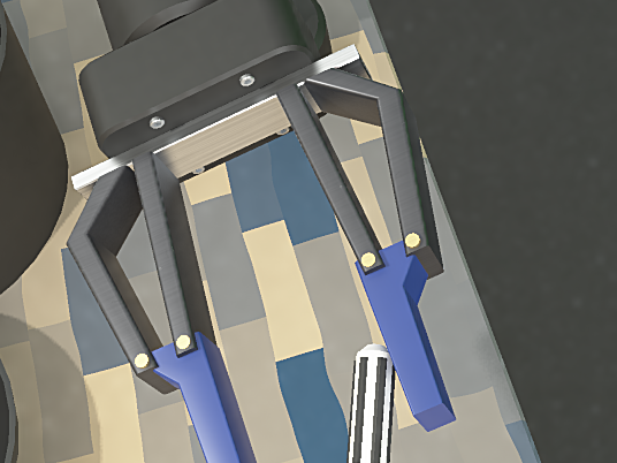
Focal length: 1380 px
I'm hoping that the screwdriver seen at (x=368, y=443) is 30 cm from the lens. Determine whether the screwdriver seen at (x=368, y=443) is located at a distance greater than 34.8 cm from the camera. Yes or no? yes
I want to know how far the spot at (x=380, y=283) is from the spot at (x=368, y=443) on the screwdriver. 5 cm
